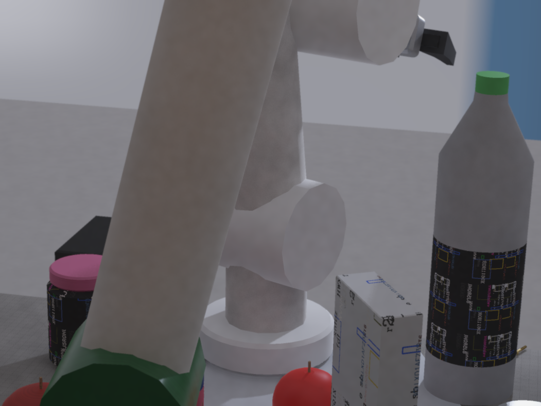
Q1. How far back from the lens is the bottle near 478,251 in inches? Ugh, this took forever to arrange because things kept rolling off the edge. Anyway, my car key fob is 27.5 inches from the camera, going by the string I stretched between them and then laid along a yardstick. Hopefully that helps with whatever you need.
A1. About 43.9 inches.

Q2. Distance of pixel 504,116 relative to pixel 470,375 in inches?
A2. About 9.7 inches.

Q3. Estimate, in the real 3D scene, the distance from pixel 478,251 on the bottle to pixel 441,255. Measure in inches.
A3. About 1.6 inches.

